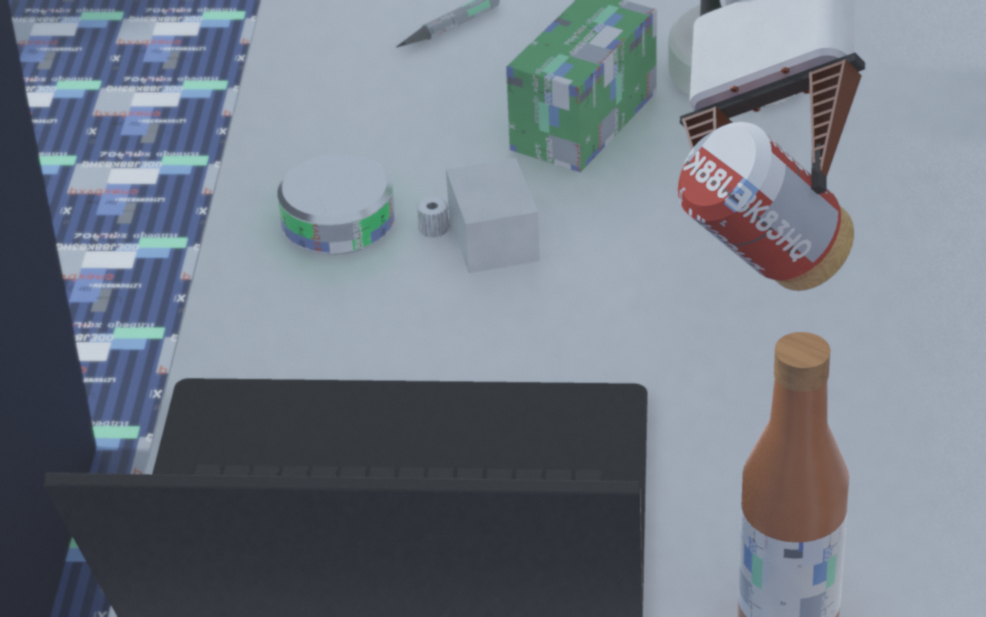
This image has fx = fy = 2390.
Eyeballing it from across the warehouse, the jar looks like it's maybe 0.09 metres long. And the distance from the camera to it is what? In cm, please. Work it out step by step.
True span ≈ 10.8 cm
Edges: (696, 146), (836, 272)
Span in pixels = √((836 − 696)² + (272 − 146)²) = 188 px
Depth = focal length × true span ÷ span in pixels = 2390 × 10.8 ÷ 188 = 137.3 cm
